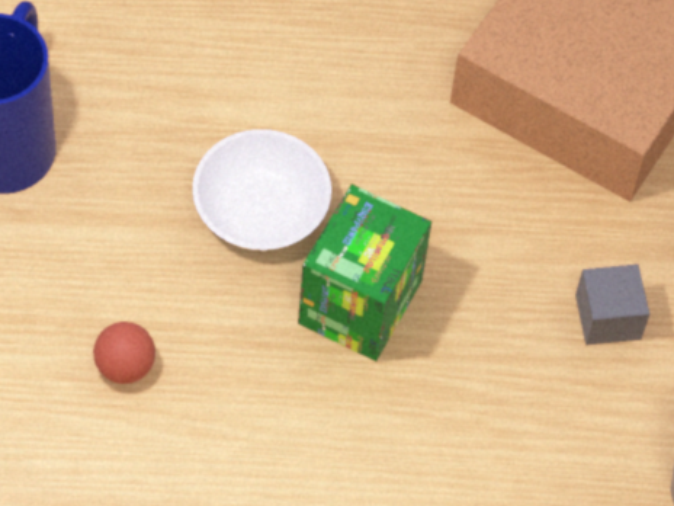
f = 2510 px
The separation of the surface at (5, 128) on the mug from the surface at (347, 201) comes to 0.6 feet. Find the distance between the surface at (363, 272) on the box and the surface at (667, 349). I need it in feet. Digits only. 0.6
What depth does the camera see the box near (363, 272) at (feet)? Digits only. 4.2
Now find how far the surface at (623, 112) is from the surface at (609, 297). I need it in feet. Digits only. 0.3
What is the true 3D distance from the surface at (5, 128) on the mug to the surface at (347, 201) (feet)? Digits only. 0.6
